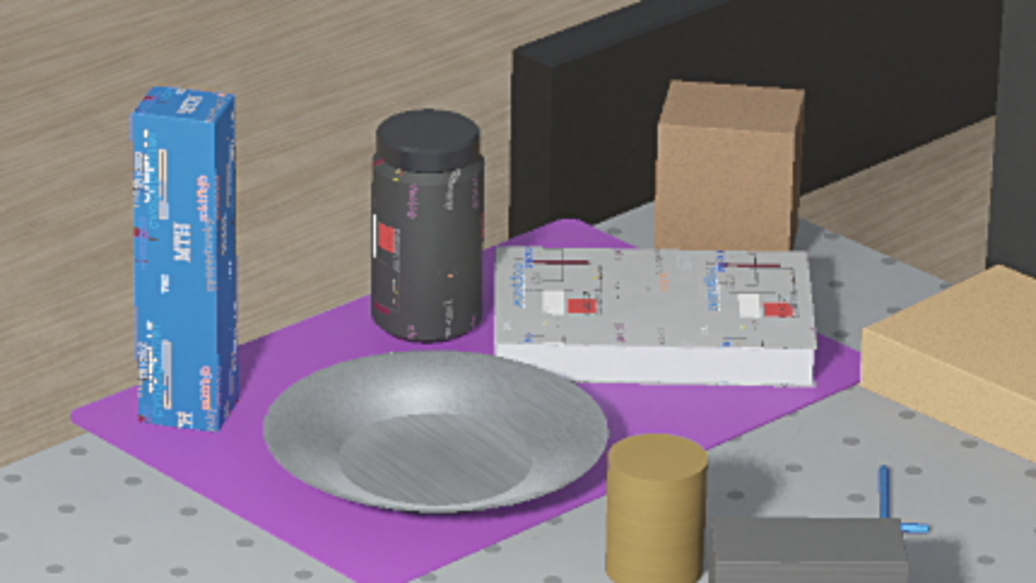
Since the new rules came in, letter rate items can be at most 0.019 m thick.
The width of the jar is 0.06 m.
